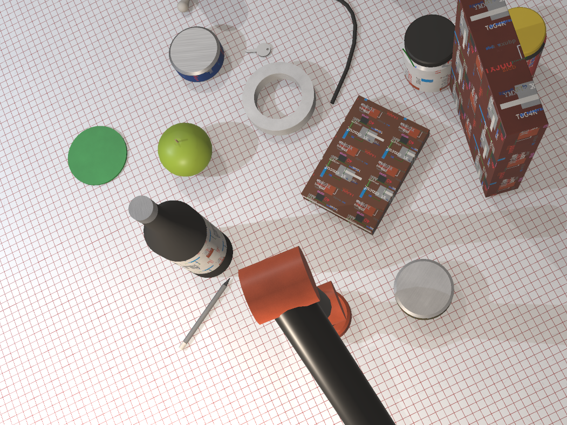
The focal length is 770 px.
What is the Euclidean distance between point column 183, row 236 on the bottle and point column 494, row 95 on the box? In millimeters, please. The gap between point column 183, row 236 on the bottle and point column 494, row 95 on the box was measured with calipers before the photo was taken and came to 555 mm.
555 mm
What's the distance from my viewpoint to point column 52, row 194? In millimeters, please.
1674 mm
